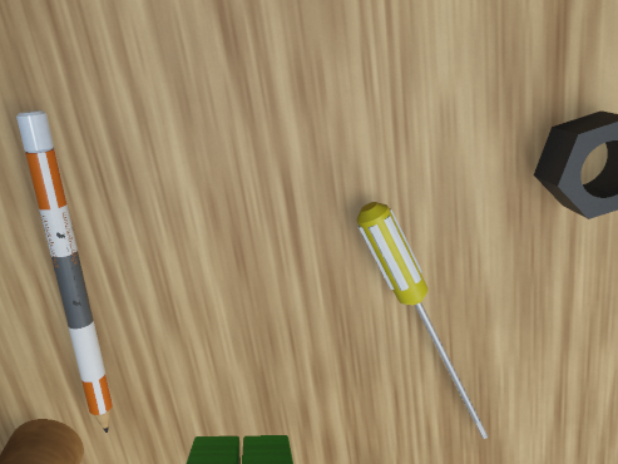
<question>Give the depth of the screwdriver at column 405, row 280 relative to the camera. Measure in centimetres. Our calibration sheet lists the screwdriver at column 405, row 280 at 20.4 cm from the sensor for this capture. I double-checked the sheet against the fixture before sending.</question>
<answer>It's 20.4 cm away.</answer>
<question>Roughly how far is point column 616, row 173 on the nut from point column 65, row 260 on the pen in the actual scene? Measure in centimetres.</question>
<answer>I get 20.4 cm.</answer>
